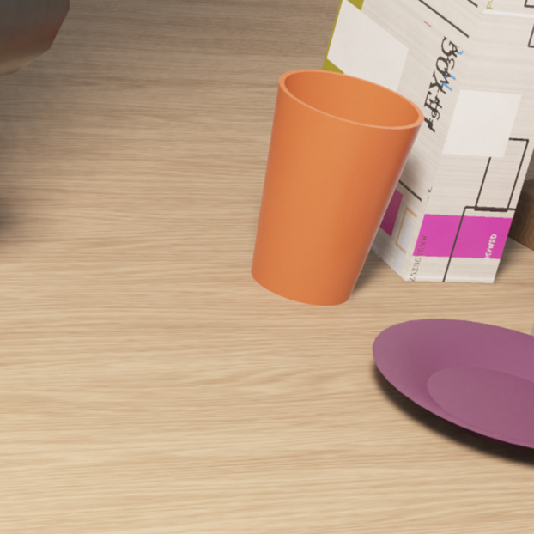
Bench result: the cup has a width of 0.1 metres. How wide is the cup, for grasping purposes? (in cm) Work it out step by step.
Real span = 10.0 cm (as stated)
No estimate is needed, so the answer is 10.0 cm.
